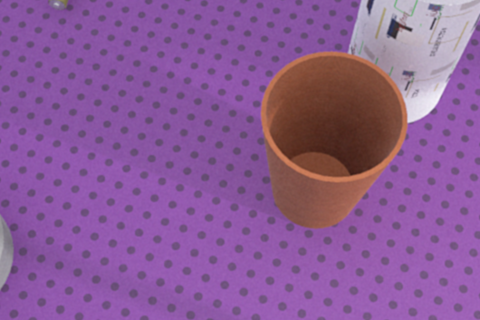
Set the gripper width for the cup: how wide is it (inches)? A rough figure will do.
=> My estimate is 3 inches.
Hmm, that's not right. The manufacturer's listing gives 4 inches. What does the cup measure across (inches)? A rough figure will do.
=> 4 inches wide.
